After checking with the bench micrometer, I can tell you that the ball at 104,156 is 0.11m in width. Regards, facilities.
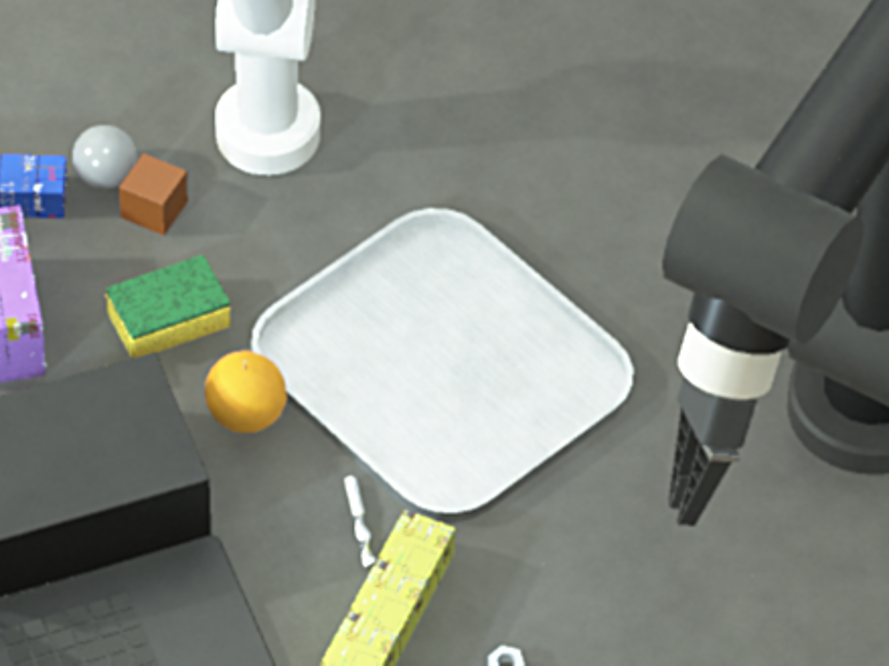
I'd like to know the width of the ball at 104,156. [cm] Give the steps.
True size ≈ 11.0 cm (as stated)
Answer: 11.0 cm
